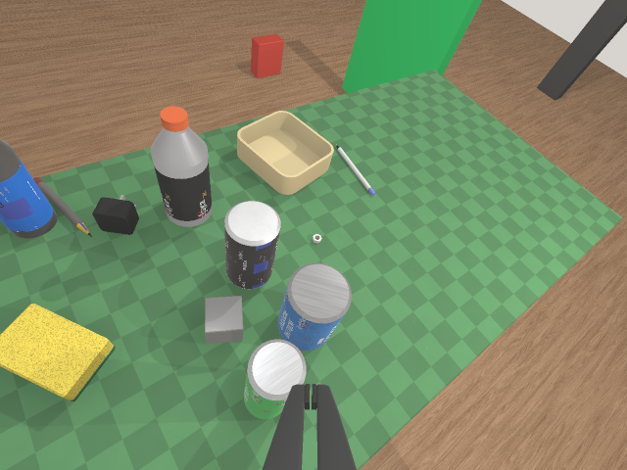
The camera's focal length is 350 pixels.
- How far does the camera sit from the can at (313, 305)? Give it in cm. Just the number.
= 37.4
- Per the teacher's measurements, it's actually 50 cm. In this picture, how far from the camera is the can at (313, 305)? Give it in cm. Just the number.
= 50
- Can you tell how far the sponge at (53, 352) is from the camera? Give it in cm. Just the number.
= 49.7
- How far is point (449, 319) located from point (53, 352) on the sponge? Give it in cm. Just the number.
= 67.7
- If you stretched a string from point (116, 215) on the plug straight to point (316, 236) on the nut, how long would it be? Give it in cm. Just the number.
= 38.4
